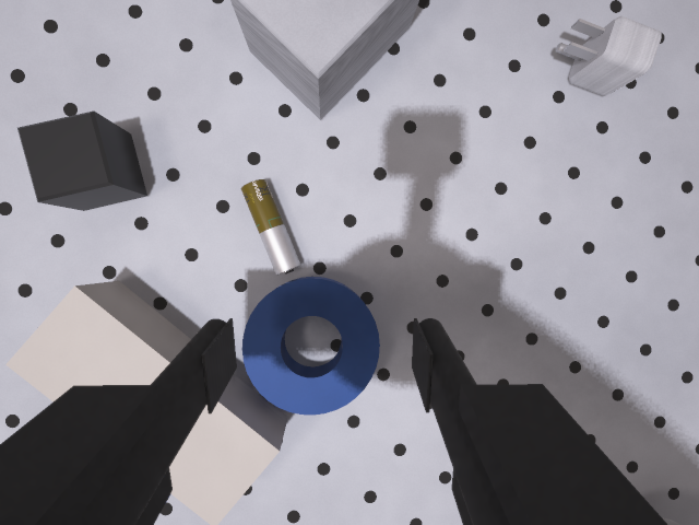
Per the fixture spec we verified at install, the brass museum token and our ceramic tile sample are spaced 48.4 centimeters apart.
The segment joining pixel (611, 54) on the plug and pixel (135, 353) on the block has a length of 27.1 centimeters.
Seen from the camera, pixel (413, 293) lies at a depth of 21 centimeters.
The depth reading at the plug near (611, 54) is 18.2 centimeters.
